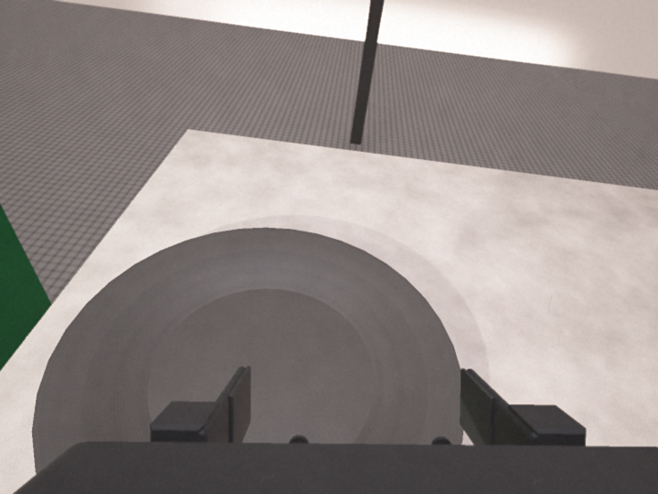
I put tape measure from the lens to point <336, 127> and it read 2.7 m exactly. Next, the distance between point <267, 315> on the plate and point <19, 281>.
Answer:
0.661 m
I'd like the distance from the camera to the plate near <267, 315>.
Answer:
0.33 m
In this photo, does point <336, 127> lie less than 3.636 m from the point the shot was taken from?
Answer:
yes
